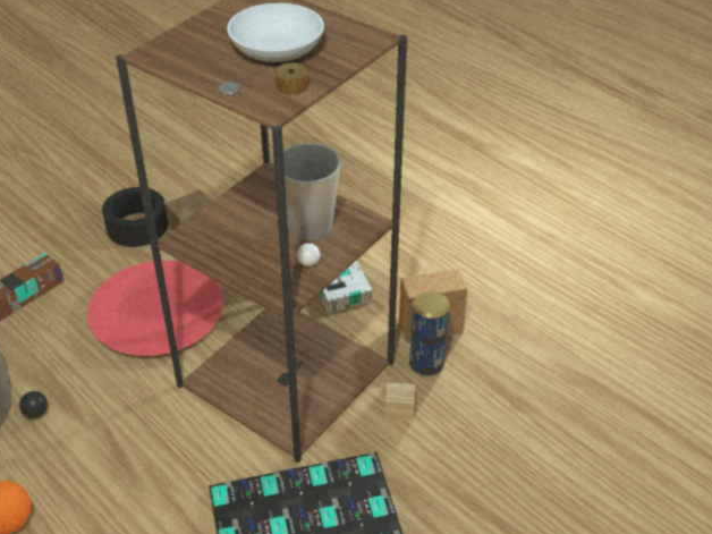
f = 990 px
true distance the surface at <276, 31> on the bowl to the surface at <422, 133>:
857 millimetres
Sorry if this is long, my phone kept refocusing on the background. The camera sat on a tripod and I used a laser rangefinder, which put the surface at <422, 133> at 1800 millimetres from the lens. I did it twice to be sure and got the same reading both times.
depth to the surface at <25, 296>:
1460 millimetres
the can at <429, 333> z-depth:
1307 millimetres
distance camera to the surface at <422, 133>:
1800 millimetres
